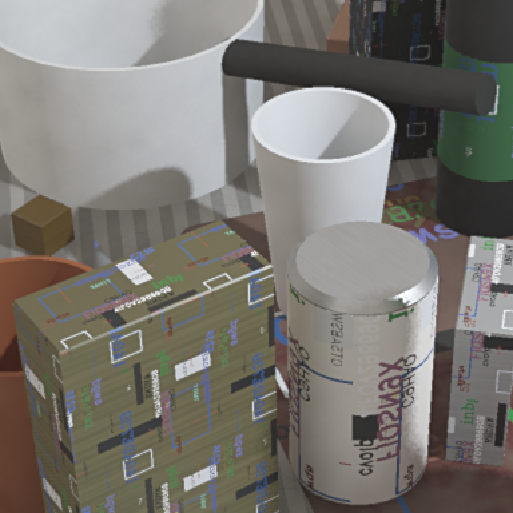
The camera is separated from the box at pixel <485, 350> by 69 centimeters.
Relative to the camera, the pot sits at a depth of 86 centimeters.
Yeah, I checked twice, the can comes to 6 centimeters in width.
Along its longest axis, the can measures 12 centimeters.
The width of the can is 6 centimeters.
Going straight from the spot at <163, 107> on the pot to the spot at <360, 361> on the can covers 26 centimeters.
